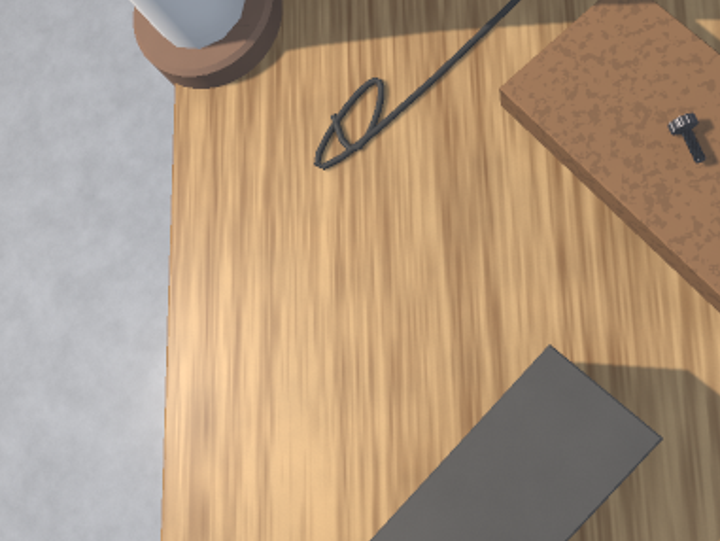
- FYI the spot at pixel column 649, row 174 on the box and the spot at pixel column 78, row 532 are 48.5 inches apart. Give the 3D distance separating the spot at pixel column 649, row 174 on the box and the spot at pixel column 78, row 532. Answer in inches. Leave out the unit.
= 48.5
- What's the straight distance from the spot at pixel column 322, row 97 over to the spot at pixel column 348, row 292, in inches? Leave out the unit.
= 4.5
